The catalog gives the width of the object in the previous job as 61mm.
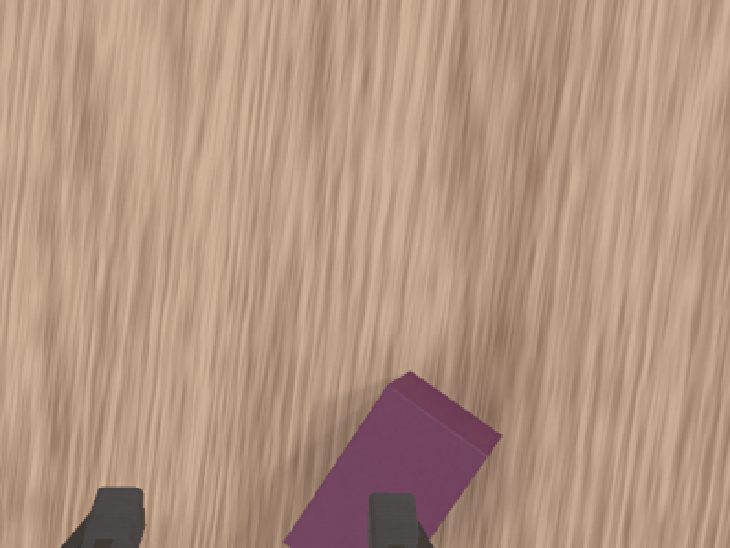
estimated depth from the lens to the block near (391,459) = 242mm
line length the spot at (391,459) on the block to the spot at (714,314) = 83mm
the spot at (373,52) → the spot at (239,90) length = 38mm
